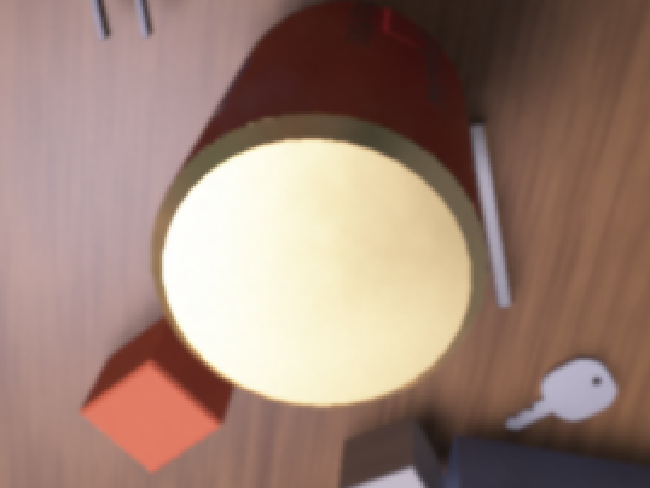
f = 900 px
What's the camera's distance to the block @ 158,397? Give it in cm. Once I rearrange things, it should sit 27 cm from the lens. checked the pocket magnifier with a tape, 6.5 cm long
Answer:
31.3 cm
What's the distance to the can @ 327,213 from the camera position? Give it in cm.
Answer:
19 cm
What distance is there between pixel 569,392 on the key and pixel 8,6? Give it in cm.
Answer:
23.3 cm
